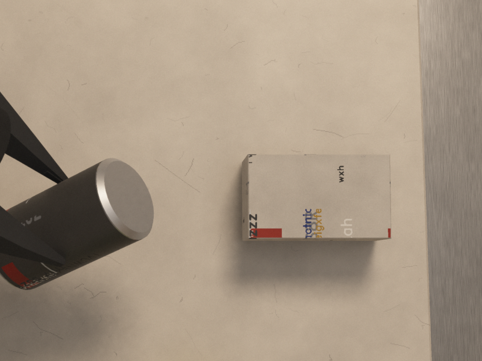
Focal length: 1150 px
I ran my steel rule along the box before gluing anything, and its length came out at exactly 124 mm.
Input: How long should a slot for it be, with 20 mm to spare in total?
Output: Going by the figure you gave, it's 144 mm.
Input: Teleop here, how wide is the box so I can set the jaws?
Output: 72 mm wide.
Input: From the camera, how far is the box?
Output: The camera is 963 mm from the box.
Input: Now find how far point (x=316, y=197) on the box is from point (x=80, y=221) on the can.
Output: Straight line: 222 mm.
